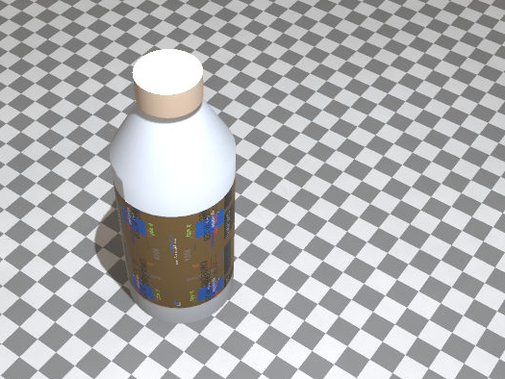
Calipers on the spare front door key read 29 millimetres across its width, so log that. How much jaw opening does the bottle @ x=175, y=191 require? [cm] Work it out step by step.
Distance ≈ 38.5 cm
Edges: (113, 186), (235, 186)
Size in the image = 235 − 113 = 122 px
Focal length ≈ 820 px
Real size = distance × size in the image / focal length = 38.5 × 122 / 820 = 5.7 cm
